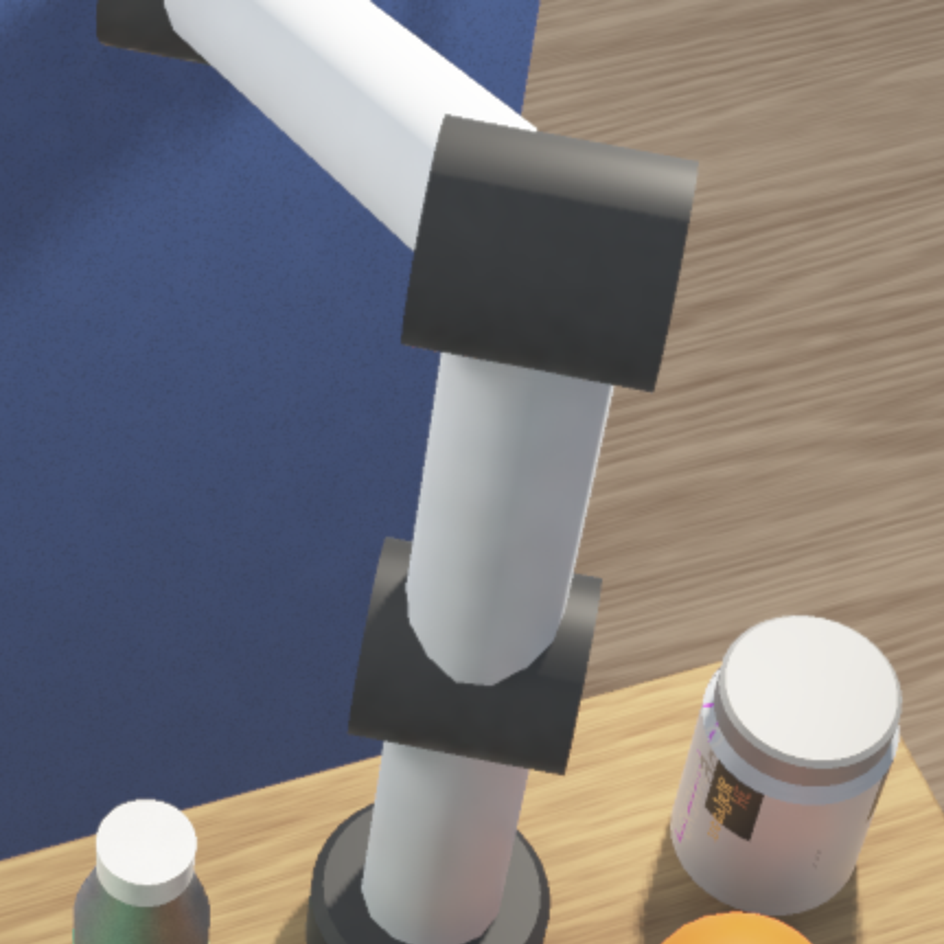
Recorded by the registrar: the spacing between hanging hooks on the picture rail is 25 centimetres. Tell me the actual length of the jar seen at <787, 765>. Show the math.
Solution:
Depth ≈ 118.6 cm
Opposite edges: (739, 907), (834, 622)
Size in the image = √((834 - 739)² + (907 - 622)²) = 300 px
Focal length ≈ 3470 px
Real size = depth × size in the image / focal length = 118.6 × 300 / 3470 = 10.3 cm
